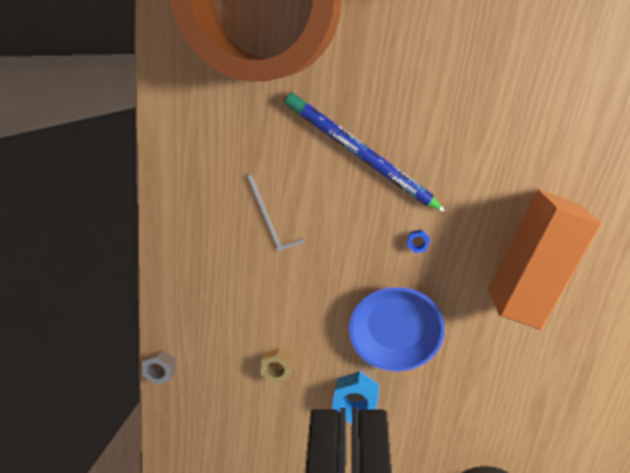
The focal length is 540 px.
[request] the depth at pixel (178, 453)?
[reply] Looks like 0.533 meters.
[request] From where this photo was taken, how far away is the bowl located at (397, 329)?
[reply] It's roughly 0.453 meters from the lens.
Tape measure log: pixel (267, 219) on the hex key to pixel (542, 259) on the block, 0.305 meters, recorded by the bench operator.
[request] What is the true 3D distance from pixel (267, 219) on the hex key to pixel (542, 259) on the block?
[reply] The stated value is 0.305 meters.
